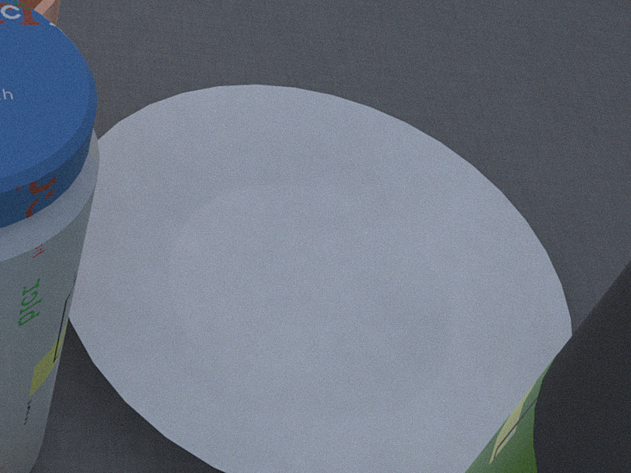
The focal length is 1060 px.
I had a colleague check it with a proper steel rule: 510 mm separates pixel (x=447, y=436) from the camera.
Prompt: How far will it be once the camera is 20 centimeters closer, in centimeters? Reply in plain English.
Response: That comes to 31 centimeters.

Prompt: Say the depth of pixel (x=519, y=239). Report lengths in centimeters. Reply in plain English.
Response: That's 60.7 centimeters.

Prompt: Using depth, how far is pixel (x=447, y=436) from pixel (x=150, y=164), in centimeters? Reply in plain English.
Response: Straight line: 21.2 centimeters.

